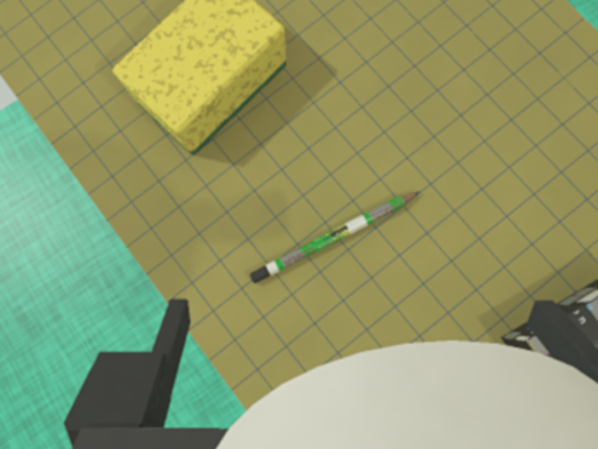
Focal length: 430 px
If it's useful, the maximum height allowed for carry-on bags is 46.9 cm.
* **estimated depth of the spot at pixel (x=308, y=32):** 31 cm
